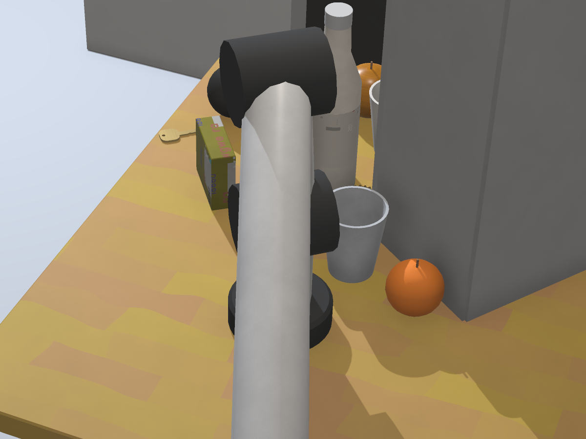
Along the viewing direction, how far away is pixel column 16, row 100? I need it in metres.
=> Estimated at 3.46 m.
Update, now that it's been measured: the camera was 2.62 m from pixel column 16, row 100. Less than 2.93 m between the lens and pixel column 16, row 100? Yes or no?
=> Yes.
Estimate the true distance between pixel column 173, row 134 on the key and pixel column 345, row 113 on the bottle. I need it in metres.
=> I get 0.19 m.
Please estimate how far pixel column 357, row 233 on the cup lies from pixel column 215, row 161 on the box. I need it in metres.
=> I get 0.15 m.
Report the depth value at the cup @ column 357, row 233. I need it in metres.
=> 1.19 m from the camera.
